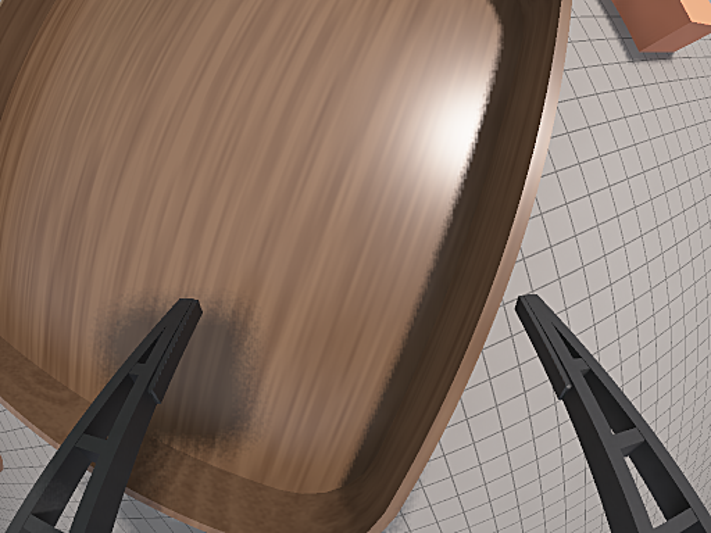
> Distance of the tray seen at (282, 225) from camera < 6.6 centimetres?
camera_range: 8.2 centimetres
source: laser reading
no
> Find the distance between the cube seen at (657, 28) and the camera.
6.7 centimetres
